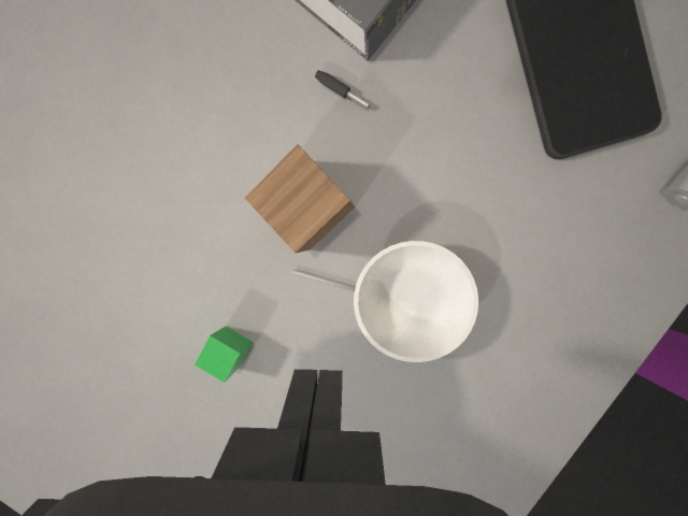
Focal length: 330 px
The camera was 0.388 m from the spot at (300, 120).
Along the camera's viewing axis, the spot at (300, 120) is 0.388 m out.
